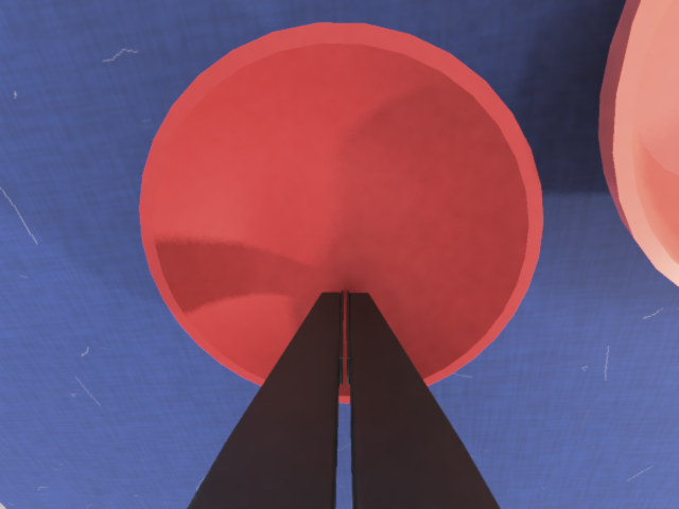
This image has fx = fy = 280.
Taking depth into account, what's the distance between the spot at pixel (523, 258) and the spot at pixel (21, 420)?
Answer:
Around 22.2 cm, point to point.
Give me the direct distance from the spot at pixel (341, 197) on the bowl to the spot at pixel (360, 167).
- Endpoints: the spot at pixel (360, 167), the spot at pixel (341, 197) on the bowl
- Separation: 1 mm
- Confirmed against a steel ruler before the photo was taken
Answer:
It looks closer to 1 cm, so I'd double-check that 1 mm.
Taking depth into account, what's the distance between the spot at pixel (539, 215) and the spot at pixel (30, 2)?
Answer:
About 13.4 cm, straight-line.
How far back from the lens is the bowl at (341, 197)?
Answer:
Around 8.2 cm.
